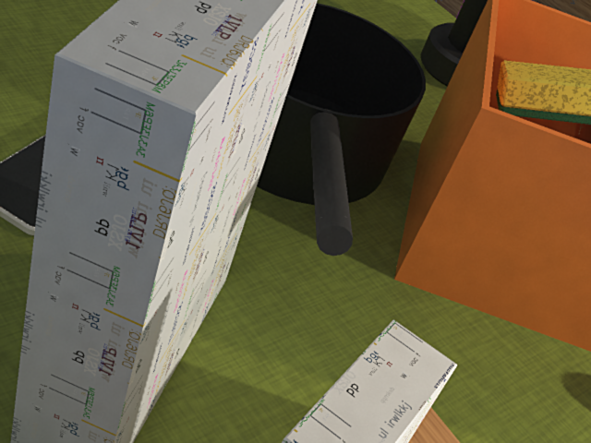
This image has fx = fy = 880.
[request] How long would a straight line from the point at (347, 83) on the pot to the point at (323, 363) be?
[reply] ~32 centimetres
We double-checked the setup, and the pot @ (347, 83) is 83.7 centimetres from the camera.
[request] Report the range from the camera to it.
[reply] 83.7 centimetres
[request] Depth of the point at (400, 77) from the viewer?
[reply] ~79 centimetres
